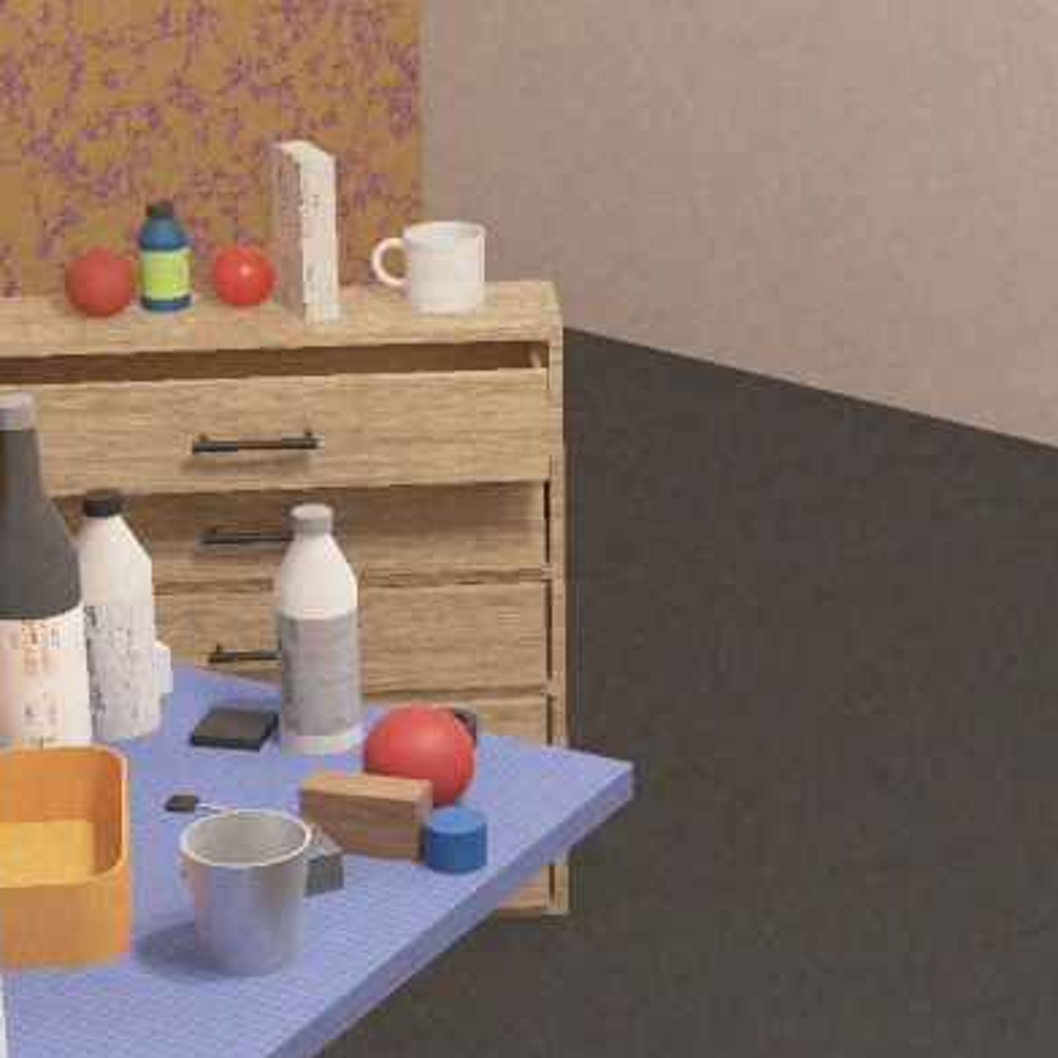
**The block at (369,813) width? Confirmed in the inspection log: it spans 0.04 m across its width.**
0.04 m.

